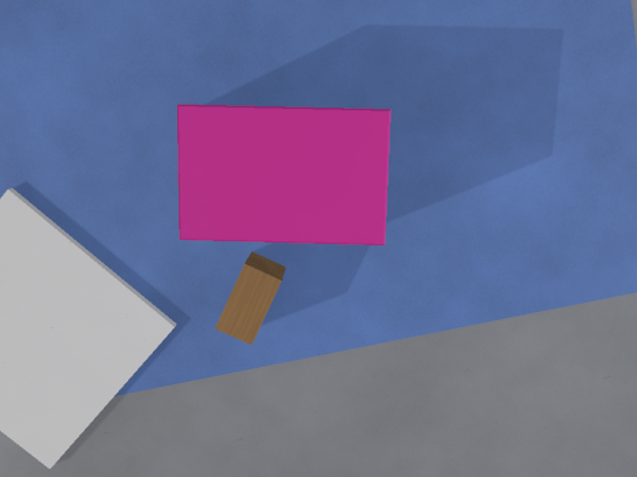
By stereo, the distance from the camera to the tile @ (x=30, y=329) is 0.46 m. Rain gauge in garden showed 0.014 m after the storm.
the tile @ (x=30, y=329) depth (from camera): 0.46 m
